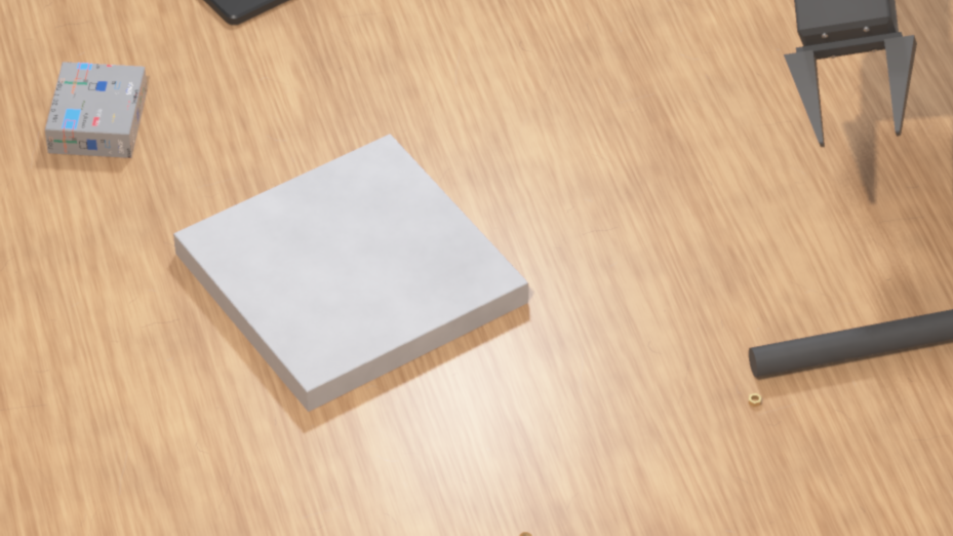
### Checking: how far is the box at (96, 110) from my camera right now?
289cm

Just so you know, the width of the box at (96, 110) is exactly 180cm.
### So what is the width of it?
That 180cm doesn't fit this picture. I'd estimate 8cm.

